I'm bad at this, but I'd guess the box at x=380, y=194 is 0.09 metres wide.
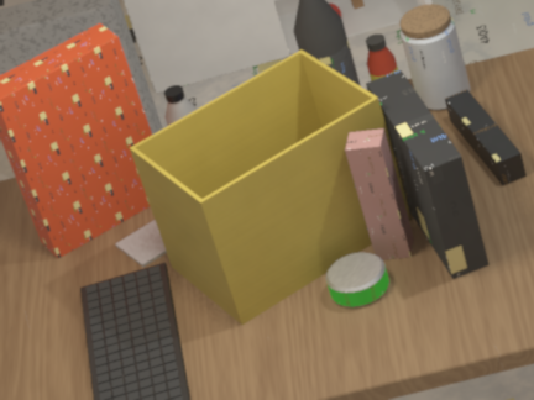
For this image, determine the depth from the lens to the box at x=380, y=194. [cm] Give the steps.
Actual size ≈ 5.7 cm
Edge pixels: (360, 200), (399, 189)
Apparent size = √((399 - 360)² + (200 - 189)²) = 41 px
Focal length ≈ 2220 px
Distance = focal length × actual size / apparent size = 2220 × 5.7 / 41 = 308.6 cm
